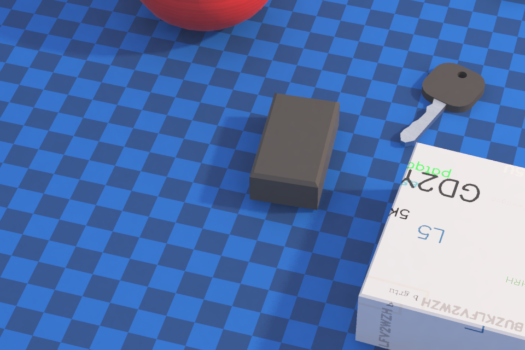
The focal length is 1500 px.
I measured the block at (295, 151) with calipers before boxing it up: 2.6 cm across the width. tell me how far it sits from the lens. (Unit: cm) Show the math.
True size ≈ 2.6 cm (given)
Opposite edges: (259, 142), (329, 159)
Apparent size = √((329 - 259)² + (159 - 142)²) = 72 px
Distance = focal length · true size / apparent size = 1500 · 2.6 / 72 = 54.2 cm
